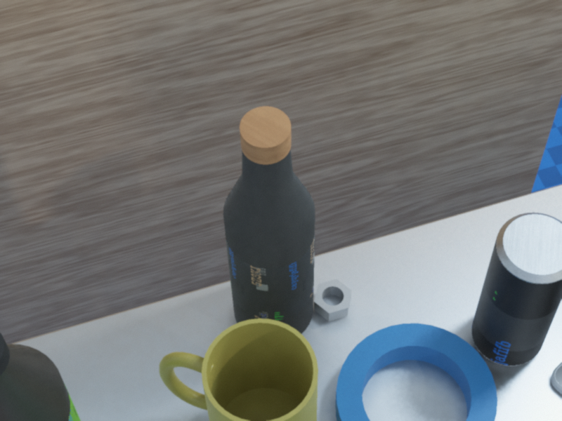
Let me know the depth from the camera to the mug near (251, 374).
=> I'd say 80 centimeters.
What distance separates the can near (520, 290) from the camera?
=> I'd say 73.5 centimeters.
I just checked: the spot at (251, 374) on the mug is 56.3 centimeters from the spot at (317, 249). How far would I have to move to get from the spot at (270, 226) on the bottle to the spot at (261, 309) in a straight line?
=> I get 10.2 centimeters.
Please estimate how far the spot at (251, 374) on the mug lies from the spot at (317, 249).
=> The stated value is 56.3 centimeters.
